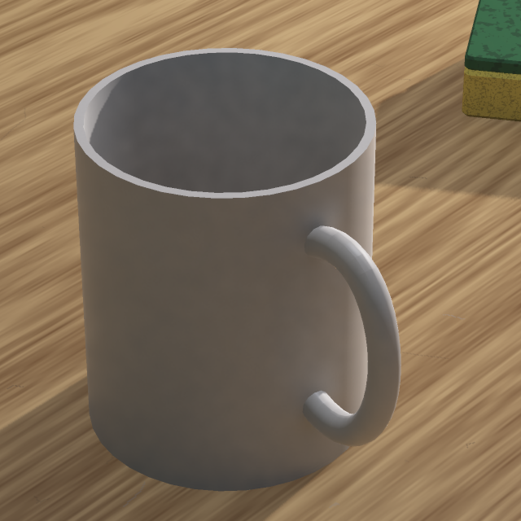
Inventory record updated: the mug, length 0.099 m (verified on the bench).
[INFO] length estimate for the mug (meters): 0.099
